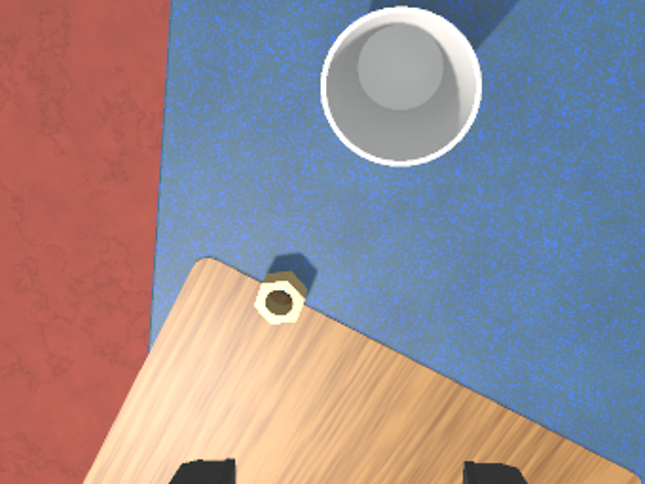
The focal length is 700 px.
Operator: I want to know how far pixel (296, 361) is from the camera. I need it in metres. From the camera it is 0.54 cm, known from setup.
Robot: I think there's been a mix-up: it looks like 0.54 m, not 0.54 cm.
